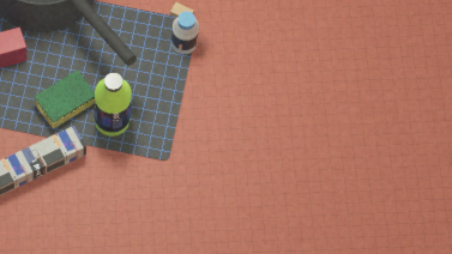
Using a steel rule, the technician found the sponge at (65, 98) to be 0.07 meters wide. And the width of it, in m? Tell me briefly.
For the sponge at (65, 98), the width is 0.07 meters.
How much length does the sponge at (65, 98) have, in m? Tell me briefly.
The span of the sponge at (65, 98) along its longest direction is 0.1 meters.
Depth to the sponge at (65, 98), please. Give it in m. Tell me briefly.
The range from the camera to the sponge at (65, 98) is 3.88 meters.
